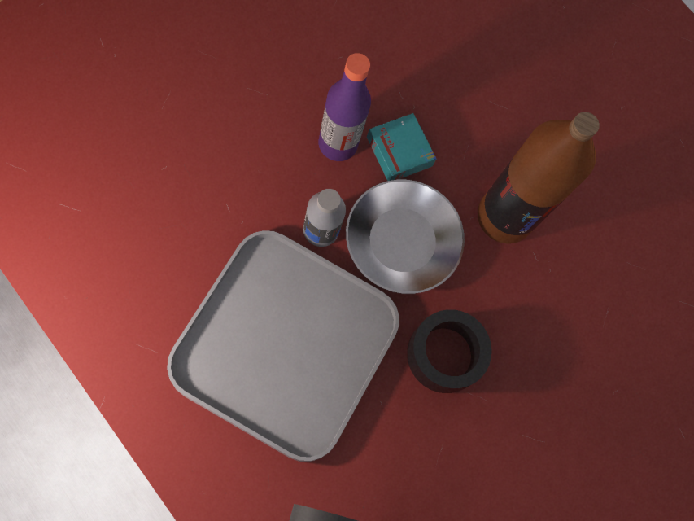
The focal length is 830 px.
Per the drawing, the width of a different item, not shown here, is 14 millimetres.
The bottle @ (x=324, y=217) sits 1104 millimetres from the camera.
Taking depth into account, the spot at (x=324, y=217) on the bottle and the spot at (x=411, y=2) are 448 millimetres apart.
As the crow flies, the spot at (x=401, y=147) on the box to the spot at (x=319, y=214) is 199 millimetres.
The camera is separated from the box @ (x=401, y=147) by 1224 millimetres.
